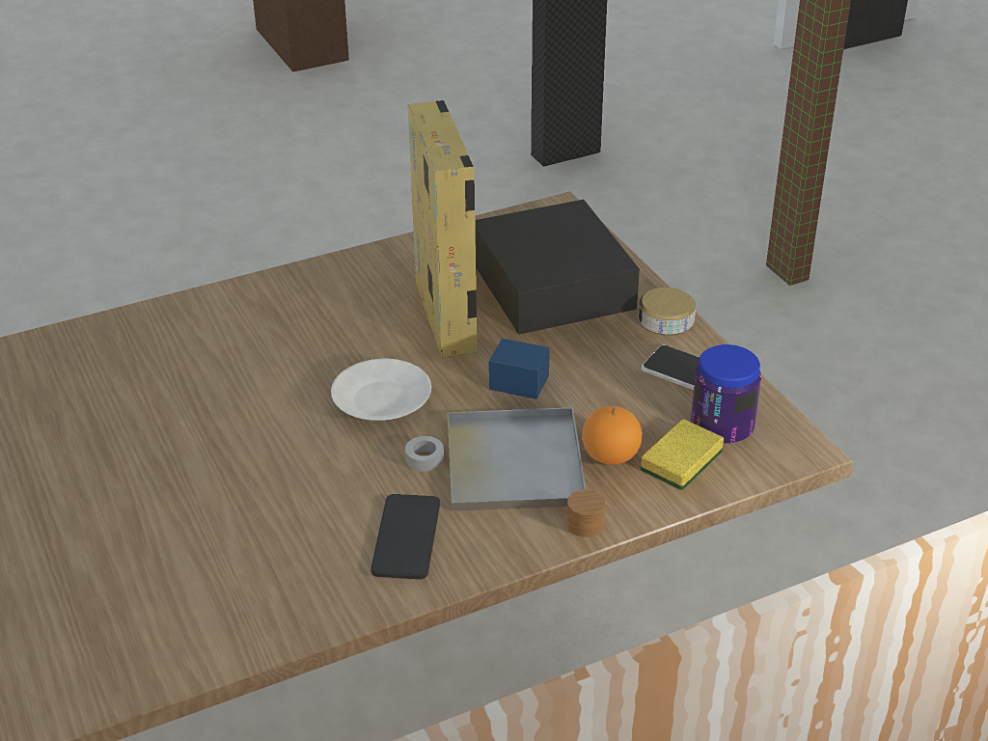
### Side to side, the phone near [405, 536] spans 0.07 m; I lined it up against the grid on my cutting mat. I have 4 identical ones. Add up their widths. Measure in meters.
0.28 m.

